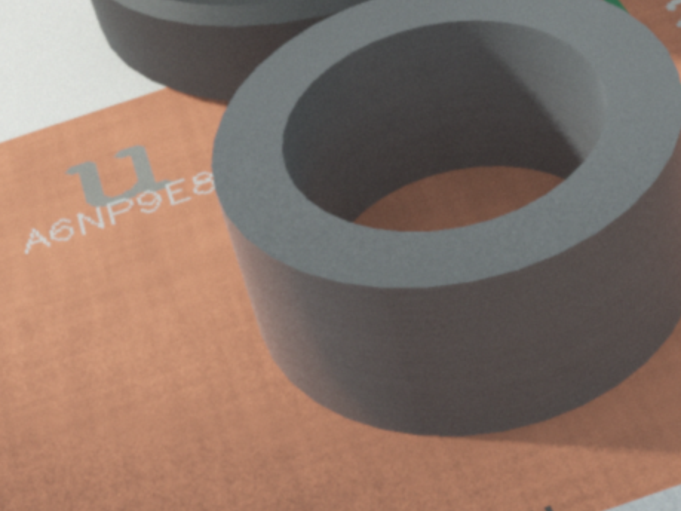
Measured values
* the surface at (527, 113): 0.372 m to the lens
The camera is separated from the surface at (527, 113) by 0.372 m.
